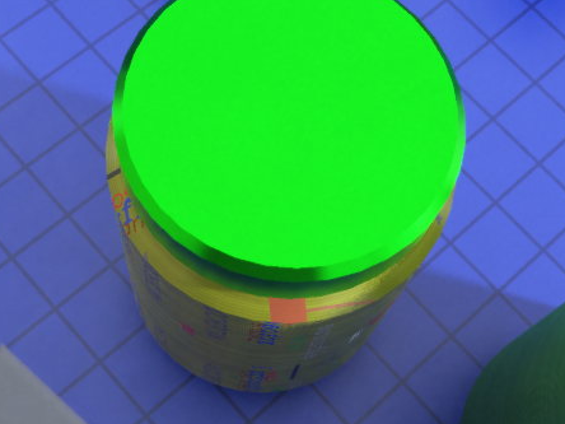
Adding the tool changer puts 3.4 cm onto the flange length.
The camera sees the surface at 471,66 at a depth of 30.1 cm.
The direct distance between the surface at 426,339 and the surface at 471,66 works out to 9 cm.
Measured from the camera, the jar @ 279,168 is 17.3 cm away.
